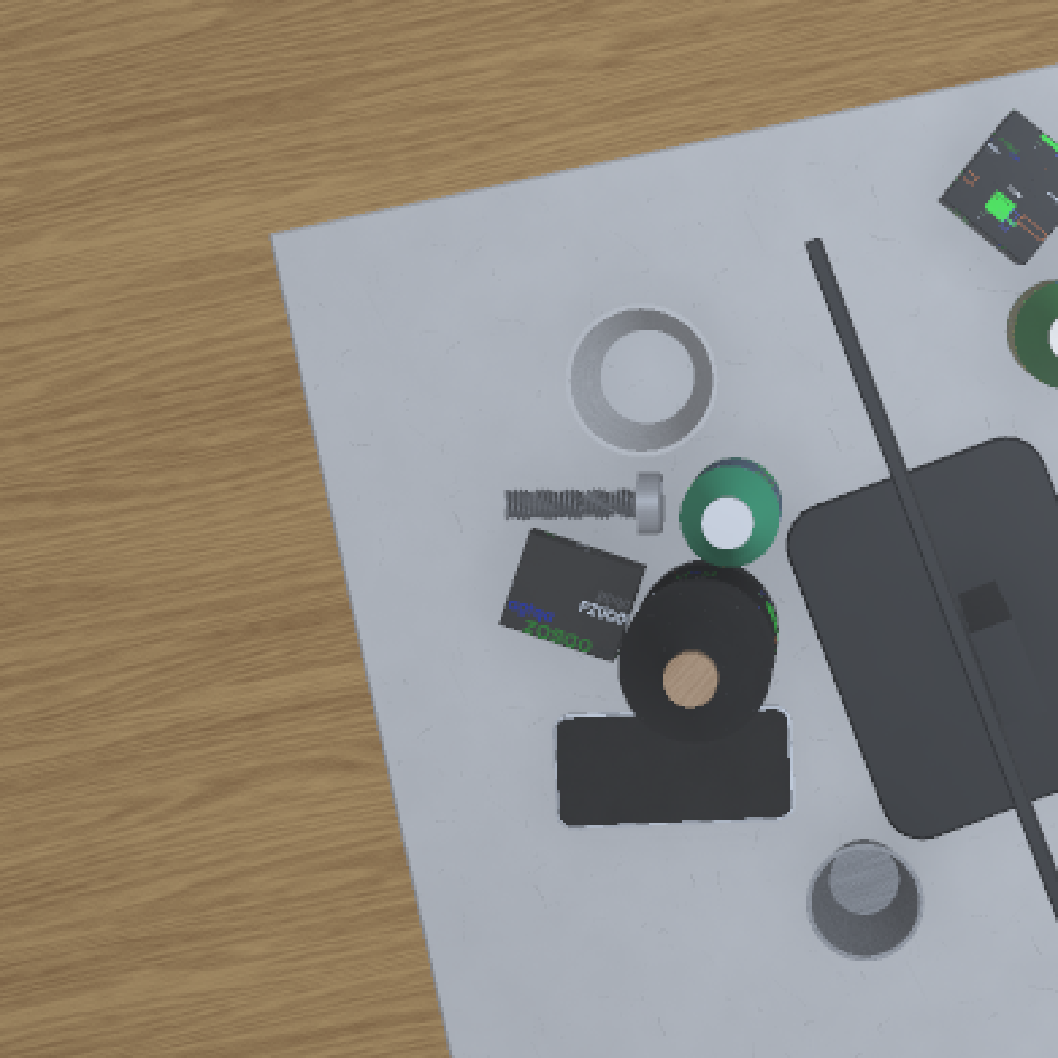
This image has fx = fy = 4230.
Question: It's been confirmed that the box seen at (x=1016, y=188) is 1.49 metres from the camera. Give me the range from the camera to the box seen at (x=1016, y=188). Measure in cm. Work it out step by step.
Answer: Depth = 149.0 cm (from the question)
There's nothing to calculate: the depth is 149.0 cm.
